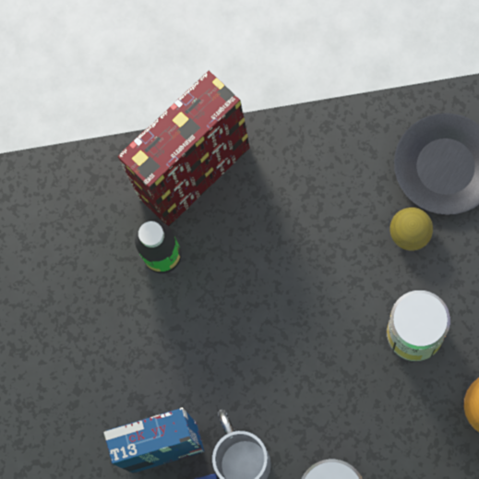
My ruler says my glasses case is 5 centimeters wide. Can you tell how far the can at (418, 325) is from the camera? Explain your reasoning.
Actual size ≈ 7.2 cm
Endpoints: (391, 312), (443, 338)
Apparent size = √((443 − 391)² + (338 − 312)²) = 58 px
Focal length ≈ 1380 px
Depth = focal length × actual size / apparent size = 1380 × 7.2 / 58 = 171.3 cm
